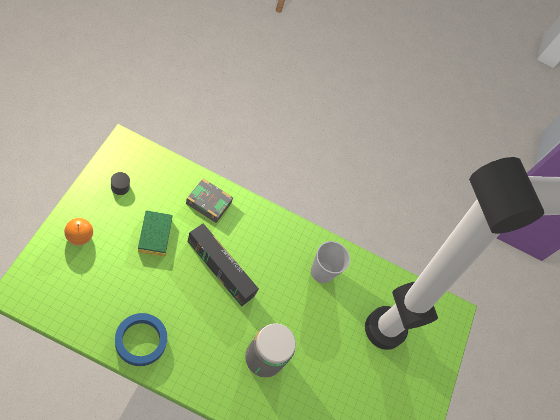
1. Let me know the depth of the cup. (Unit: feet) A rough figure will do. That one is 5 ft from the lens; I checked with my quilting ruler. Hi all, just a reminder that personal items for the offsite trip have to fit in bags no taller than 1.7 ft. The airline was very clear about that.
5
